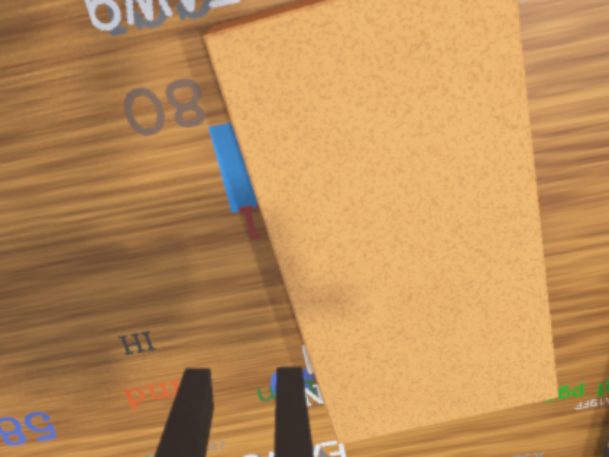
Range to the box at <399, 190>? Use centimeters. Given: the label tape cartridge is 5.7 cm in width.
15.1
